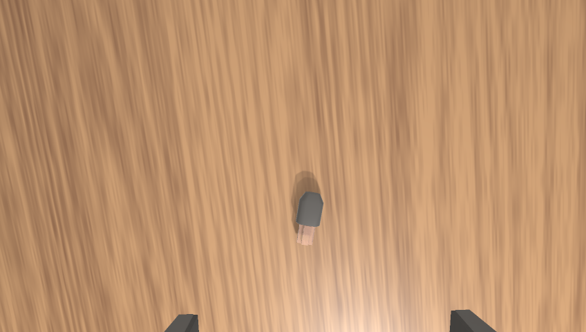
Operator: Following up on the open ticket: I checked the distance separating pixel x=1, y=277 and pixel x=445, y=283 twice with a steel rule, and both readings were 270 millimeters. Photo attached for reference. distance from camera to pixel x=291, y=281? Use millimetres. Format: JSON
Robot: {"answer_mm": 177}
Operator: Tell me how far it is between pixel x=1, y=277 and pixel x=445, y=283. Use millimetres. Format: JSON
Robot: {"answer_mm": 270}
